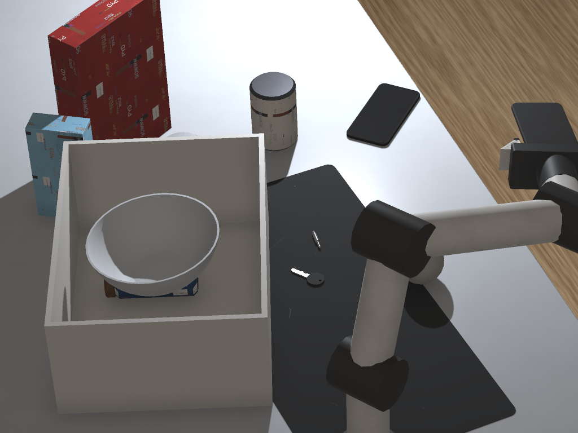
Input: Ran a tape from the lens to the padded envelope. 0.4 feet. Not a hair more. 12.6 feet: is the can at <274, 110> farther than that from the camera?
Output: No
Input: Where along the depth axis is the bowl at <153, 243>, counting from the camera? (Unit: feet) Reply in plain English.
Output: Along the camera's viewing axis, the bowl at <153, 243> is 9.6 feet out.
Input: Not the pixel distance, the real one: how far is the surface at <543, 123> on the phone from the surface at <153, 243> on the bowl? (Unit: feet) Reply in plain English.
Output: A string stretched from the surface at <543, 123> on the phone to the surface at <153, 243> on the bowl would measure 2 feet.
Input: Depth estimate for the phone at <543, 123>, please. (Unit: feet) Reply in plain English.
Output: The camera sees the phone at <543, 123> at a depth of 9.3 feet.
